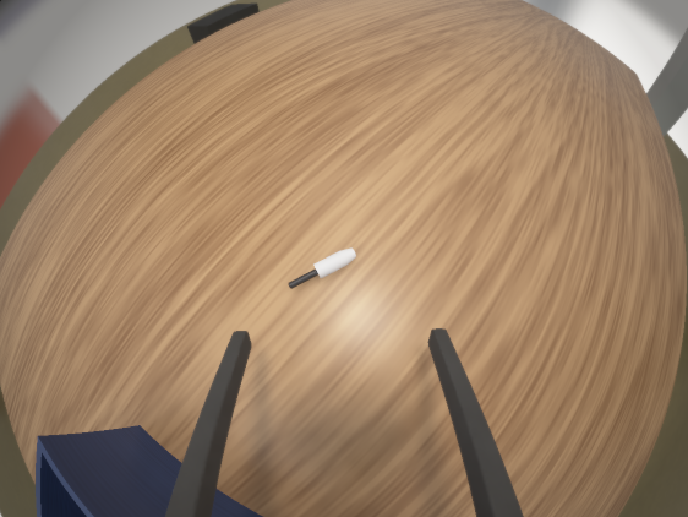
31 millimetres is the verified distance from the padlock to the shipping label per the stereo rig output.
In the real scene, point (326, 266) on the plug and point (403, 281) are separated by 45 millimetres, point to point.
